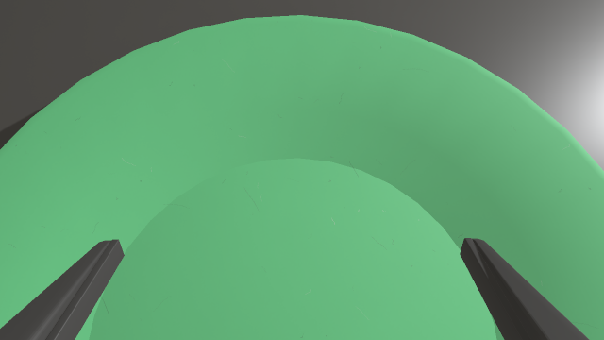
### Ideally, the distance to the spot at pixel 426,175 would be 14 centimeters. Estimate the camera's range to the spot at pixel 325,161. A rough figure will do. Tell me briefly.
The camera is separated from the spot at pixel 325,161 by 15 centimeters.

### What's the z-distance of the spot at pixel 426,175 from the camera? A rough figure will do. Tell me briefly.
The z-distance from the camera to the spot at pixel 426,175 is 15 centimeters.

